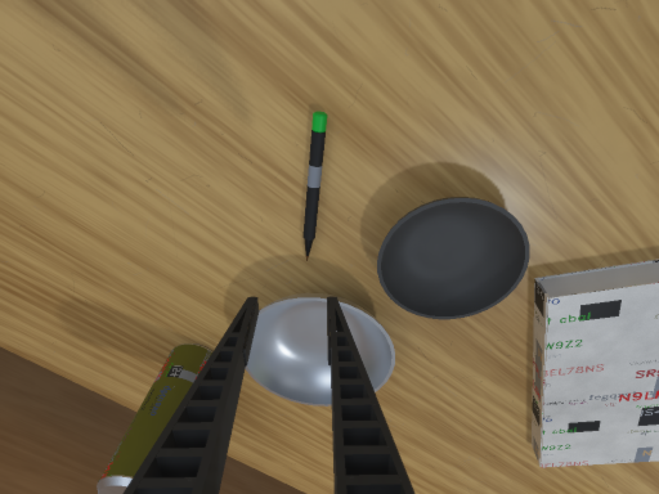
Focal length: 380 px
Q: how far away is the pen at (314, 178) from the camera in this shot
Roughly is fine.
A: Looks like 0.26 m.
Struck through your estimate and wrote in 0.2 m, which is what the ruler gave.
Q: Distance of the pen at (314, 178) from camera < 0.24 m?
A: Yes.
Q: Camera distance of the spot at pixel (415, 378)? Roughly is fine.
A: The camera is 0.29 m from the spot at pixel (415, 378).
